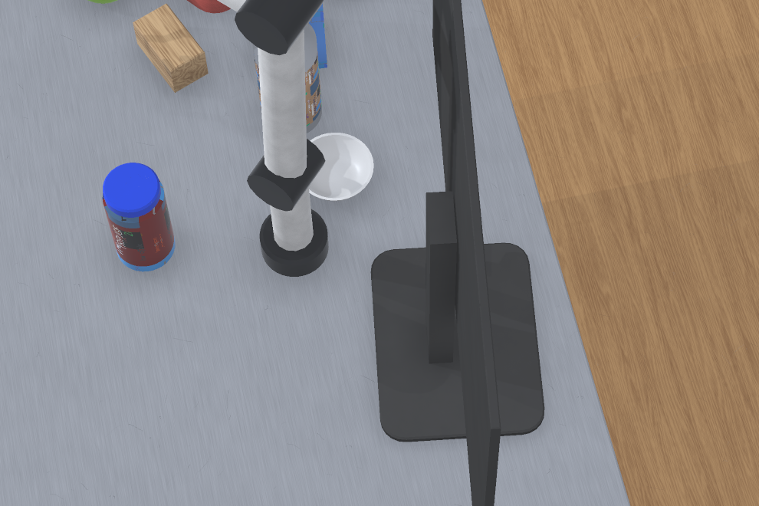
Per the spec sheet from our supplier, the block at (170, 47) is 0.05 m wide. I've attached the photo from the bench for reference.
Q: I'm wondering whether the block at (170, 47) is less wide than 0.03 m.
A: no
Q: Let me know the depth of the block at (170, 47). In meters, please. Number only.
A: 2.18
